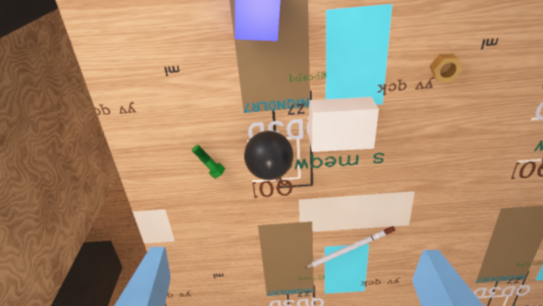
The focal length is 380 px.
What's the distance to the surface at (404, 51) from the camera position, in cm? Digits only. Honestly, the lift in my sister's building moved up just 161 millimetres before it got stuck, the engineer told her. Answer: 40
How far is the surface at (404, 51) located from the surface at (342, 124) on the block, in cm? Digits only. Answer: 9.9
